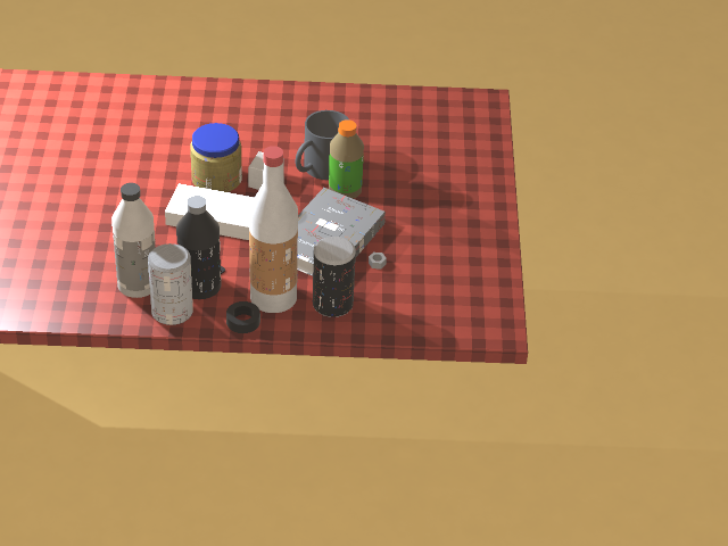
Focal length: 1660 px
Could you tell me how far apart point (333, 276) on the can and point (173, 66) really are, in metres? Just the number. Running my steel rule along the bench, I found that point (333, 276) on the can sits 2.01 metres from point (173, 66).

2.01

